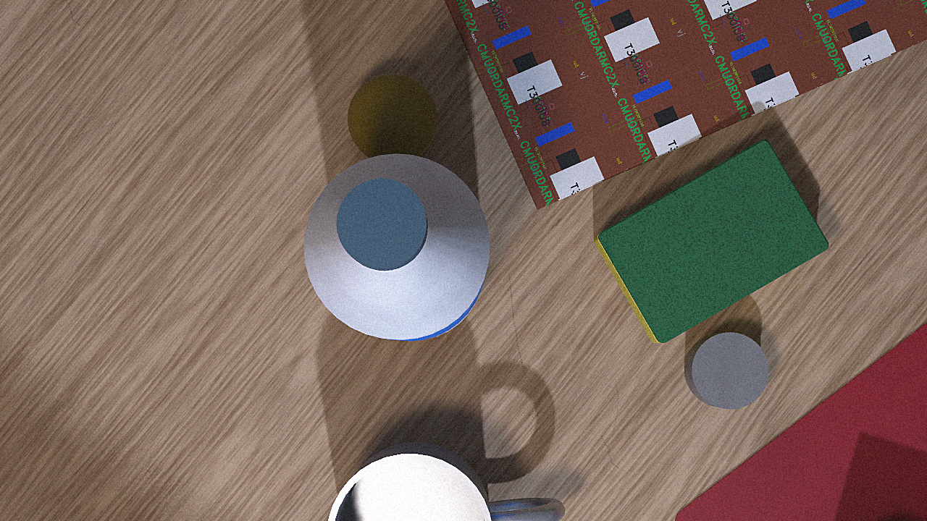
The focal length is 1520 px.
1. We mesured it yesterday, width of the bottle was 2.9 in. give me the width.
2.9 in
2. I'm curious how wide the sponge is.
~2.5 in
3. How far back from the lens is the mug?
~31.2 in
